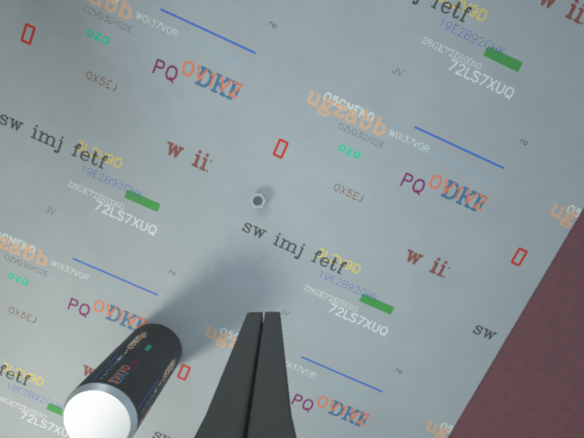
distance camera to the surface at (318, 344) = 40.9 cm
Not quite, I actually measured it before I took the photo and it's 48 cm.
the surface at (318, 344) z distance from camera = 48 cm
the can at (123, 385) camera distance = 35.3 cm
